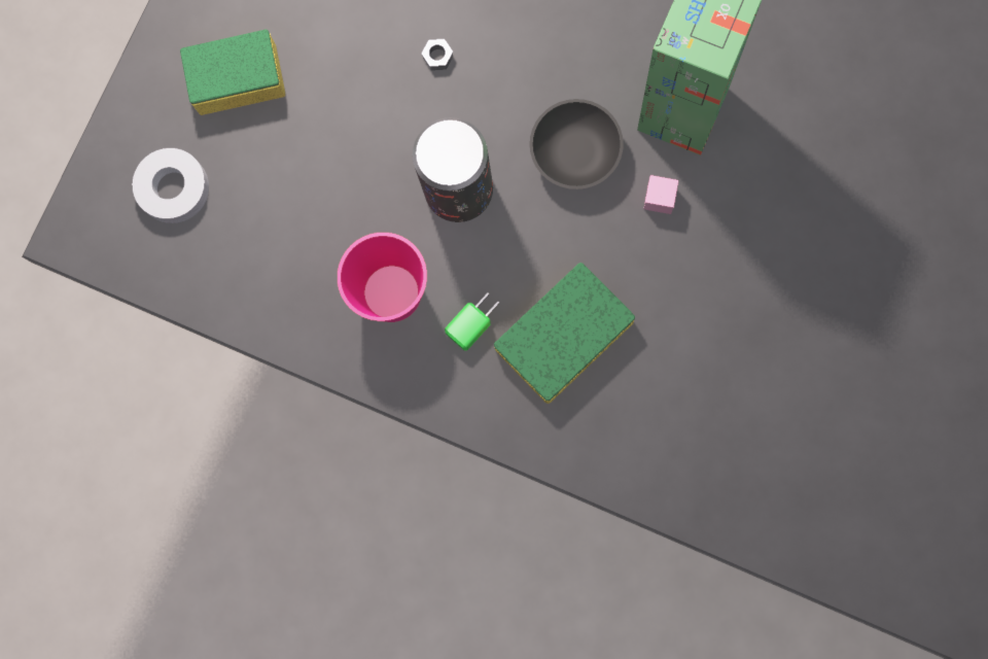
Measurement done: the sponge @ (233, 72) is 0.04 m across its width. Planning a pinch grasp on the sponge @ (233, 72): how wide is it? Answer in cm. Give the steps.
Actual size ≈ 4.0 cm (as stated)
Answer: 4.0 cm
